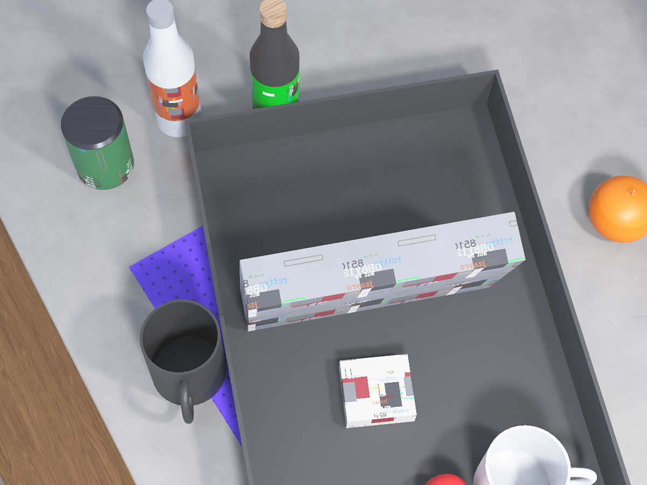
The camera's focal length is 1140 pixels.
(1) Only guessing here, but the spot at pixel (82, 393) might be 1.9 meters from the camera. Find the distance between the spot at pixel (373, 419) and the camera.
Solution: about 1.29 meters
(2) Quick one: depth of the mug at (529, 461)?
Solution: about 1.295 meters
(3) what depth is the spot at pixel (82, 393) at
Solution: about 2.113 meters
